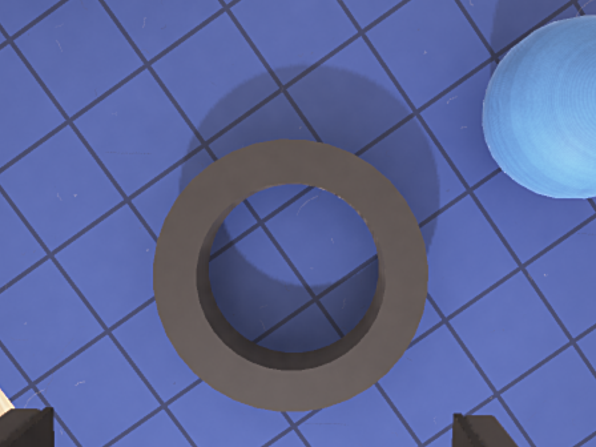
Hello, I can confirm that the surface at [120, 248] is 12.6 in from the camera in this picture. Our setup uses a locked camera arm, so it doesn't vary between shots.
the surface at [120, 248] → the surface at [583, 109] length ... 10.3 in
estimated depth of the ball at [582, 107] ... 8.6 in
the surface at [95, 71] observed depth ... 12.4 in
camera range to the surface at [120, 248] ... 12.6 in
